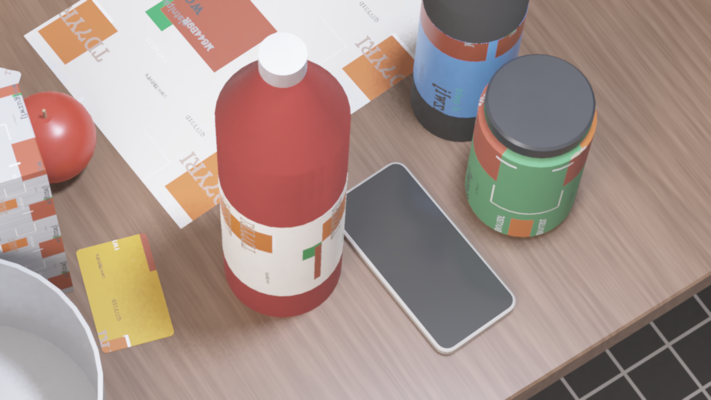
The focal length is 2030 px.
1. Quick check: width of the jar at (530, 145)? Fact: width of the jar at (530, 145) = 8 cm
Based on your figure, 8 cm.
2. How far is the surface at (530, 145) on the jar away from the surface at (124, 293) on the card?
Straight line: 32 cm.
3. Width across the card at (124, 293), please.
5 cm wide.
